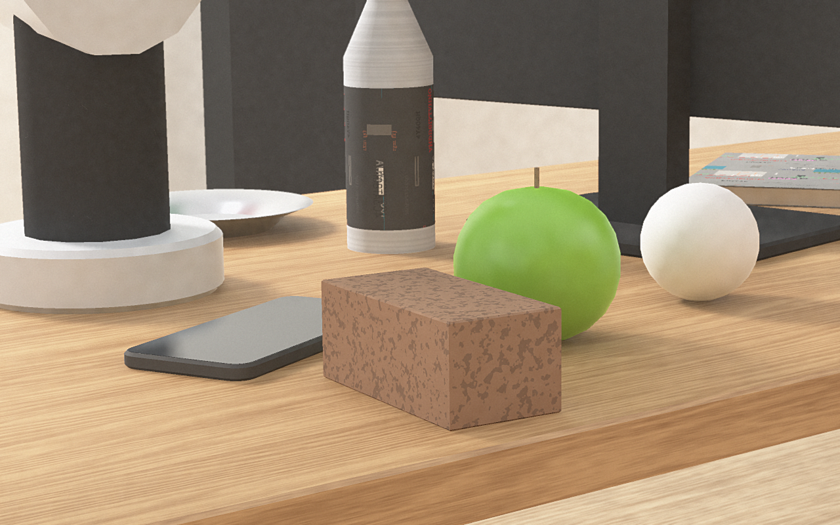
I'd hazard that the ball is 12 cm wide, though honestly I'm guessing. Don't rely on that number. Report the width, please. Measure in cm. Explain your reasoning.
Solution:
Distance ≈ 103.4 cm
Endpoints: (640, 242), (758, 242)
Span in the image = 758 - 640 = 118 px
Focal length ≈ 1920 px
True span = distance * span in the image / focal length = 103.4 * 118 / 1920 = 6.4 cm
